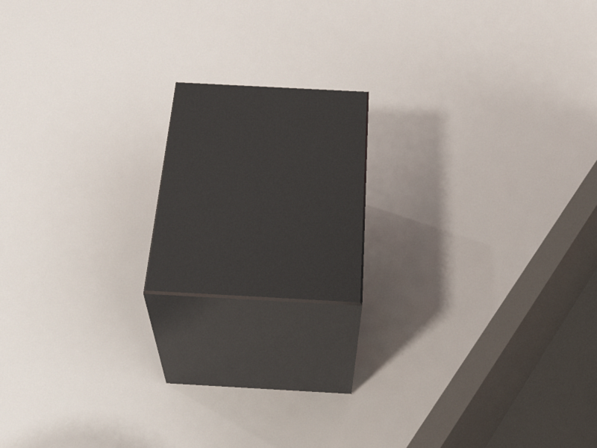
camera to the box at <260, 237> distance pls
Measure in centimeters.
35.9
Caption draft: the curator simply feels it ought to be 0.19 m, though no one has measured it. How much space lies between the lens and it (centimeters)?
35.9
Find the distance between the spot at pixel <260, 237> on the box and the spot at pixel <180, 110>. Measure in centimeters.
6.2
